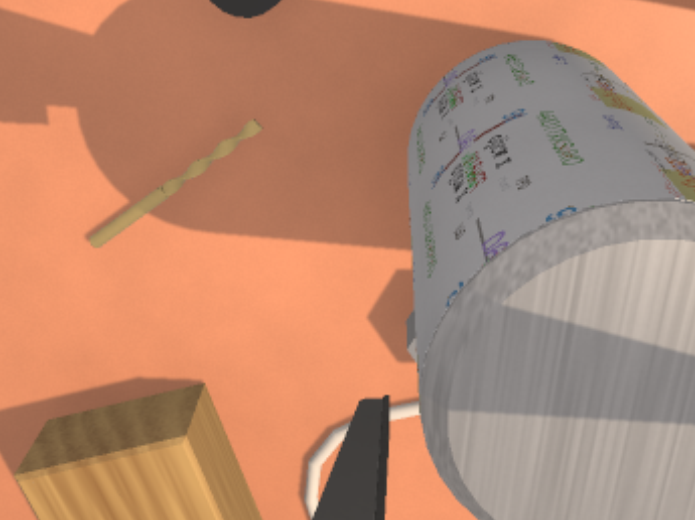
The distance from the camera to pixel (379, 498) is 10.6 cm.
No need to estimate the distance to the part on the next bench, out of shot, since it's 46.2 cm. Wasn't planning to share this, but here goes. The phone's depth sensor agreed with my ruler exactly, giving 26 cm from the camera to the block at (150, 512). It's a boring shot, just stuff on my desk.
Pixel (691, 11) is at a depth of 21.7 cm.
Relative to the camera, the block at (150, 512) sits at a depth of 26 cm.
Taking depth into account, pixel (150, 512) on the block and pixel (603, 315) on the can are 18.1 cm apart.
